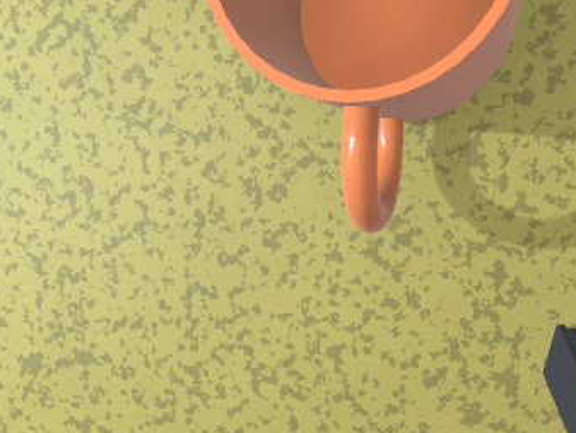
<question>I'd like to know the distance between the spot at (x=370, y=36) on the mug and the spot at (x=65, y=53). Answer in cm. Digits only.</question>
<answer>13</answer>
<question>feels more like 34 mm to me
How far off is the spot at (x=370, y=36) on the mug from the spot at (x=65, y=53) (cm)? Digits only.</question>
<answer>13</answer>
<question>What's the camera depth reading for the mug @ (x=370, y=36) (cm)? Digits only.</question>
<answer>29.1</answer>
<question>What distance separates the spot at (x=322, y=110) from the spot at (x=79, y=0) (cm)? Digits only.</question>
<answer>11.4</answer>
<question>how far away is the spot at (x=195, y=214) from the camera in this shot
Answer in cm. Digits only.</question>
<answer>31.8</answer>
